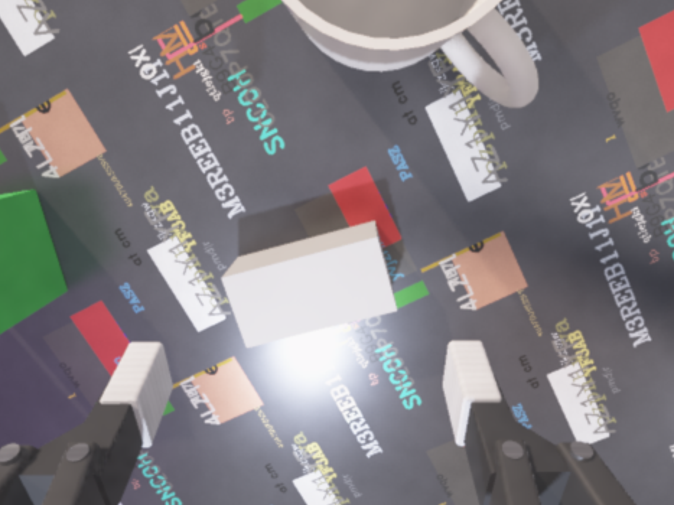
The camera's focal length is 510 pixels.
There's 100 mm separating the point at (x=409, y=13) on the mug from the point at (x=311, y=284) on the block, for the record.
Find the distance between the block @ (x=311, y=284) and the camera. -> That's 178 mm.
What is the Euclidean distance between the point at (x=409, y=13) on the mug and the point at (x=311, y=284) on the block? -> 100 mm
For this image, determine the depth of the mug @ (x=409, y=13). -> Depth: 173 mm.
